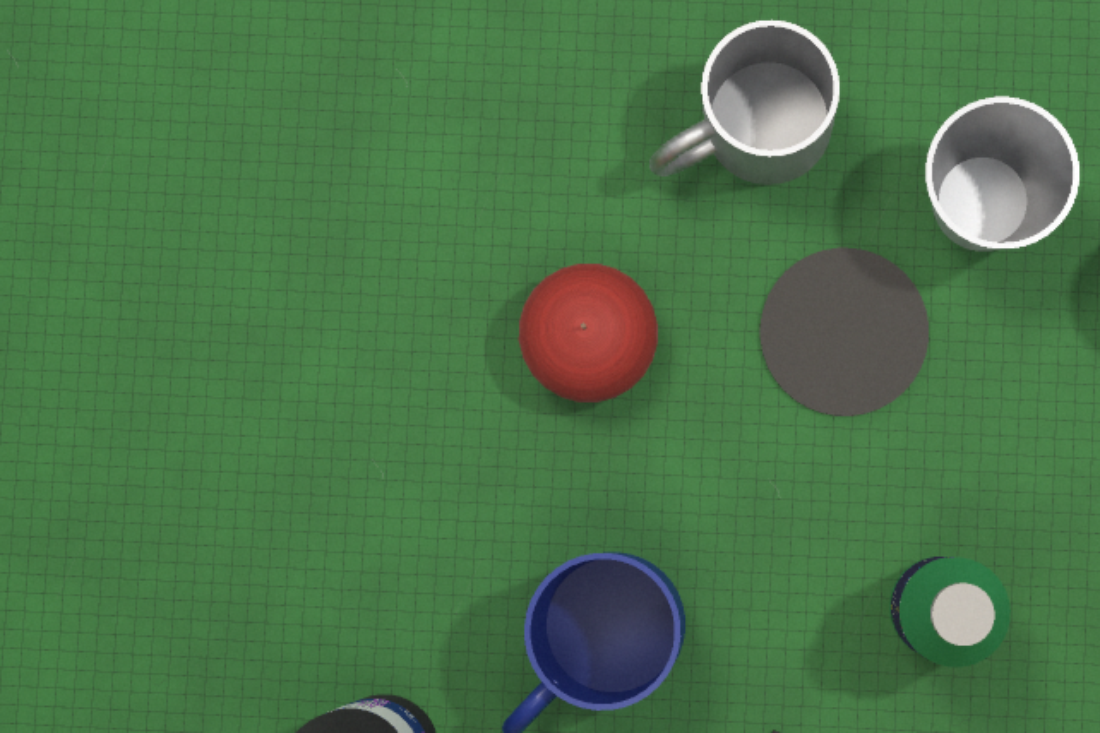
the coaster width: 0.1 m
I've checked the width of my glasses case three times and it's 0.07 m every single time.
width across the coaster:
0.1 m
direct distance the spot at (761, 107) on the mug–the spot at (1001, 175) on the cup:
0.15 m
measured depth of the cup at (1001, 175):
1.49 m
